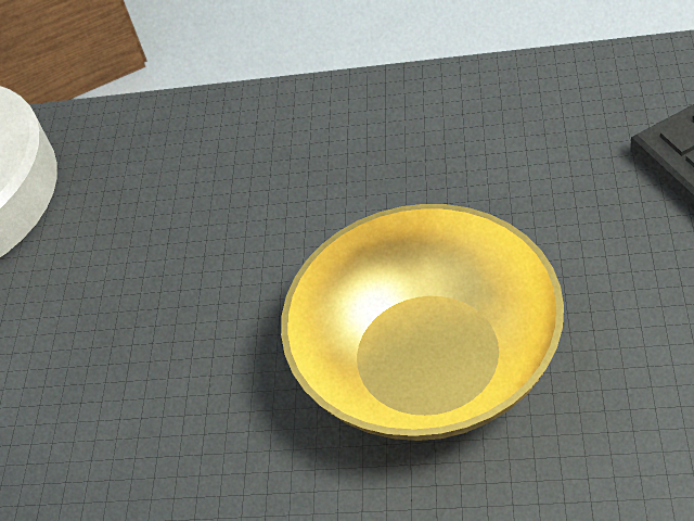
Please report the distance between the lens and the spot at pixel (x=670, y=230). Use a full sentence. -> The distance between the lens and the spot at pixel (x=670, y=230) is 53 cm.
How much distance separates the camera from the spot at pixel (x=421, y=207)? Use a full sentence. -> The distance between the lens and the spot at pixel (x=421, y=207) is 51.4 cm.
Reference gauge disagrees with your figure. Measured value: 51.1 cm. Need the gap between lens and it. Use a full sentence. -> The camera sees the spot at pixel (x=421, y=207) at a depth of 51.1 cm.
